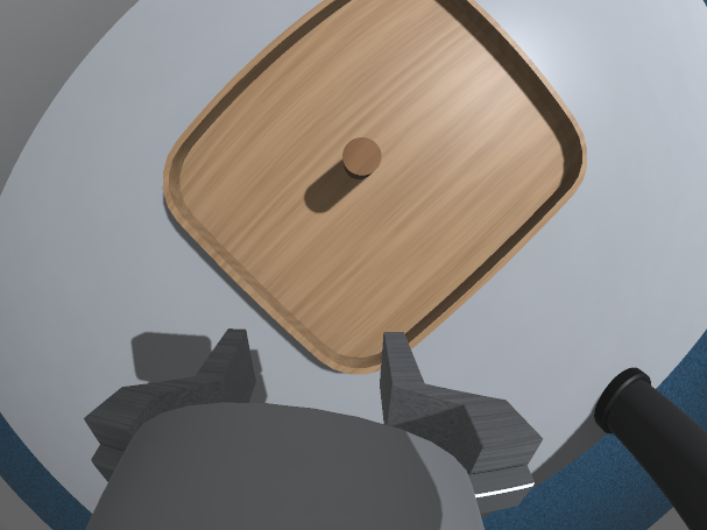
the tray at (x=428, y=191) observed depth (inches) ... 10
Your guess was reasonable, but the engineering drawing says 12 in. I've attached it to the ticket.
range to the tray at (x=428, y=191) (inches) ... 12
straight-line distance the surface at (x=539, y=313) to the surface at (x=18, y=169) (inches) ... 29
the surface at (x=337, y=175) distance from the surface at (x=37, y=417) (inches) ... 28
